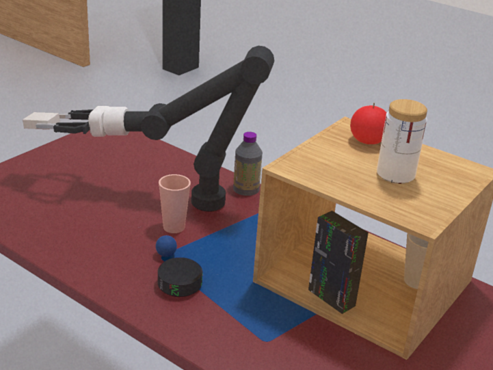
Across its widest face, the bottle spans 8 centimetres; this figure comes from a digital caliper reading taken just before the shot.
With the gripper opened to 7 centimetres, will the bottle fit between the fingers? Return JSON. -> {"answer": false}
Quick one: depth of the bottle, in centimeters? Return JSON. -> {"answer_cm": 217}
